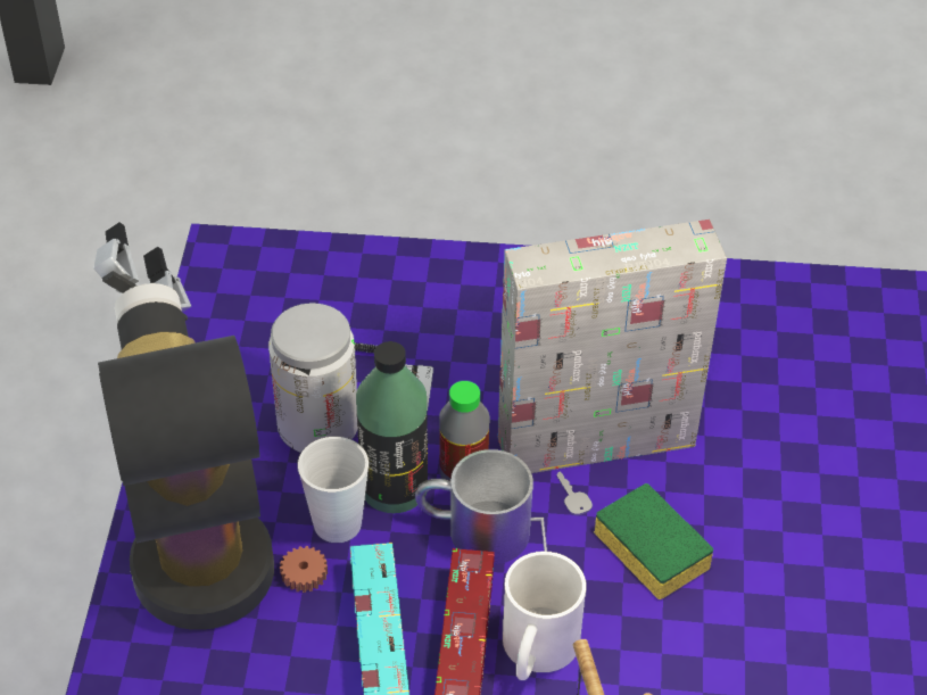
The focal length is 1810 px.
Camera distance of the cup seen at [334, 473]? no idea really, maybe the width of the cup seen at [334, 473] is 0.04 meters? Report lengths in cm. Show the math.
True size: about 5.9 cm
Endpoints: (304, 489), (364, 489)
Apparent size = 364 - 304 = 60 px
Depth = focal length * true size / apparent size = 1810 * 5.9 / 60 = 178.0 cm
